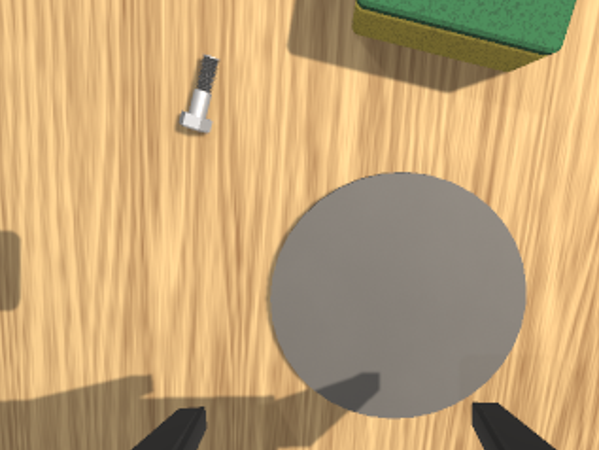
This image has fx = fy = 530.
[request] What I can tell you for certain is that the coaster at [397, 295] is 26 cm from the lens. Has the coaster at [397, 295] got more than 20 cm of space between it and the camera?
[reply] yes
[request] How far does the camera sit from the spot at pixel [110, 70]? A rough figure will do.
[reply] around 26 cm
